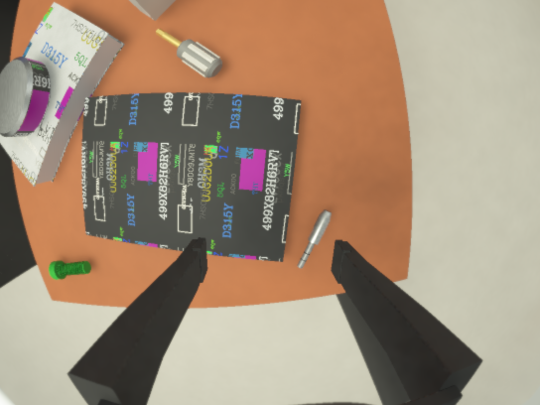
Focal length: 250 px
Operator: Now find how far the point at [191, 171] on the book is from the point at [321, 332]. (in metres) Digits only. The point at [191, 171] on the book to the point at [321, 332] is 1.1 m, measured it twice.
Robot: 1.1
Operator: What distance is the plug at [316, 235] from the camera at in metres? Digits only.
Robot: 0.239
